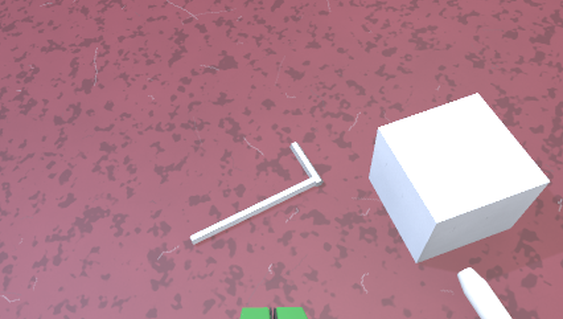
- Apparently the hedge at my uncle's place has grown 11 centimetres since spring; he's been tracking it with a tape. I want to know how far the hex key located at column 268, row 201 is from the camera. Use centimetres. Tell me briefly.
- 21.8 centimetres, roughly.
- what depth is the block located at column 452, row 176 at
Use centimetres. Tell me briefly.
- Looks like 17.6 centimetres.
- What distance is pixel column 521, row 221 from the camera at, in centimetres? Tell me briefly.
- Close to 21.2 centimetres.
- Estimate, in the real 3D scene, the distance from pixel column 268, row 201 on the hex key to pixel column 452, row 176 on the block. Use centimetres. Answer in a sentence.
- It comes to 8 centimetres.
